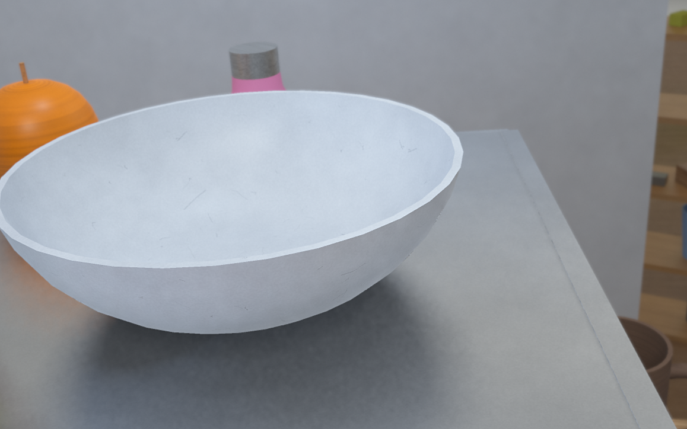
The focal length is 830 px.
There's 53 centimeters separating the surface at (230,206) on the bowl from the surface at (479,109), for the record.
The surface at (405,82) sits 82.4 centimeters from the camera.
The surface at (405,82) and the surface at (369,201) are 52.6 centimeters apart.
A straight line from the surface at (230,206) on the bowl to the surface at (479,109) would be 53 centimeters long.
